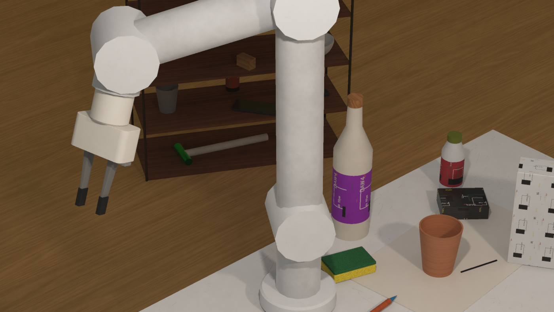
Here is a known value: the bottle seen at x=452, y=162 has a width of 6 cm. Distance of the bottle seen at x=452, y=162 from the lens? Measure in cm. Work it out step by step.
True size = 6.0 cm (given)
Opposite edges: (440, 159), (464, 161)
Size in pixels = √((464 - 440)² + (161 - 159)²) = 24 px
Focal length ≈ 1420 px
Distance = focal length · true size / size in pixels = 1420 · 6.0 / 24 = 355.0 cm
